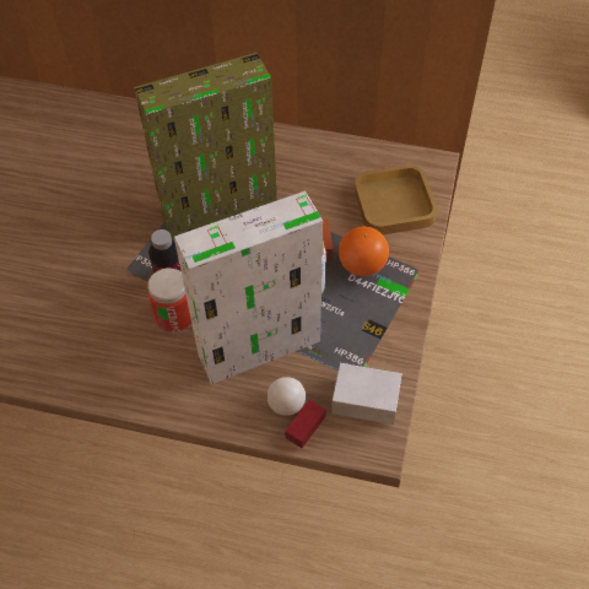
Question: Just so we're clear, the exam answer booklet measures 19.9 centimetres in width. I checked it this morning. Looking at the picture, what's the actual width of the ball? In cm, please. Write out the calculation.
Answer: Distance from the camera ≈ 127.3 cm
Endpoints: (273, 409), (299, 383)
Size in the image = √((299 - 273)² + (409 - 383)²) = 37 px
Focal length ≈ 880 px
Real size = distance from the camera × size in the image / focal length = 127.3 × 37 / 880 = 5.4 cm
